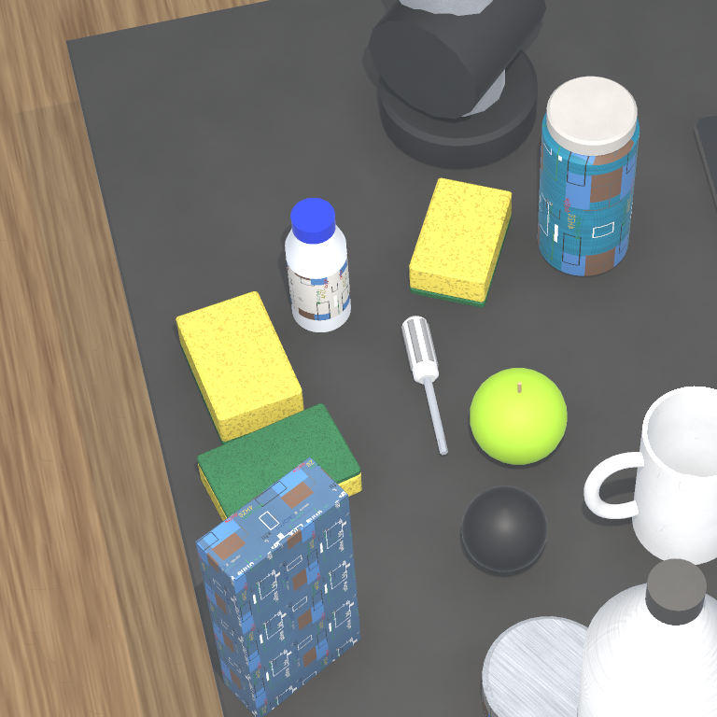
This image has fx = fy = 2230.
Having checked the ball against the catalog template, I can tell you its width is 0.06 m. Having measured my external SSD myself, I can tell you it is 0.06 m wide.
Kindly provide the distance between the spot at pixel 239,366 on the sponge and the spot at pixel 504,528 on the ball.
It comes to 0.24 m.
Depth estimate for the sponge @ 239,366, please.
That's 1.64 m.
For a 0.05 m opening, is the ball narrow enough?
no
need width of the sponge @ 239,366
0.07 m wide.
